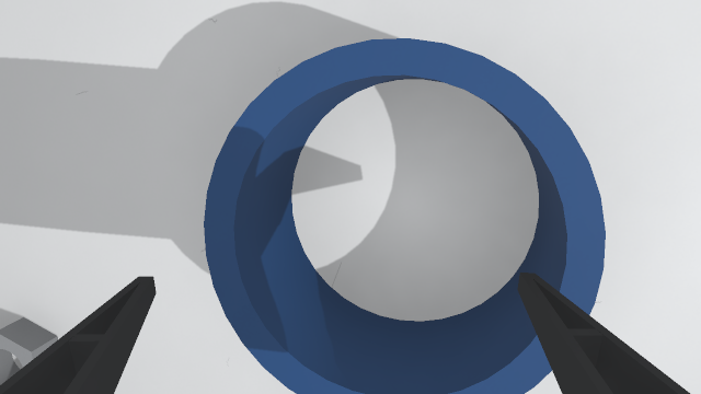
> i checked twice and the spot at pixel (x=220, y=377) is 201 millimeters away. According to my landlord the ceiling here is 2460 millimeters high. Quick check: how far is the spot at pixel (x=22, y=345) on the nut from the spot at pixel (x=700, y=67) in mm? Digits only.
229
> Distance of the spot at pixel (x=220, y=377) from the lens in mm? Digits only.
201
